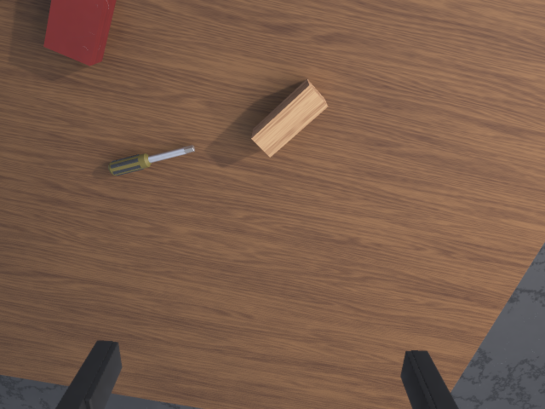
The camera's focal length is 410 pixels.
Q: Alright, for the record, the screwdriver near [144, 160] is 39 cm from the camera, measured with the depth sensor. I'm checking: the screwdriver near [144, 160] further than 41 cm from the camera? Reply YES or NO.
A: NO.
